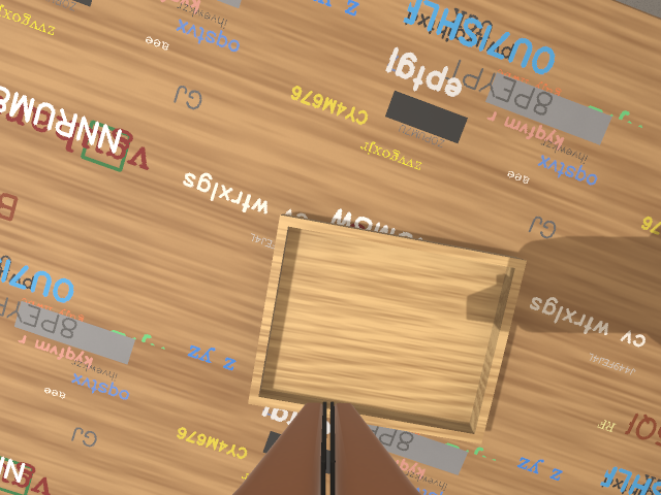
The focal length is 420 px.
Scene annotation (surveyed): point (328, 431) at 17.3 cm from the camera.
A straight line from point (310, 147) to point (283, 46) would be 3.8 cm long.
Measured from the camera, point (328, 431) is 17.3 cm away.
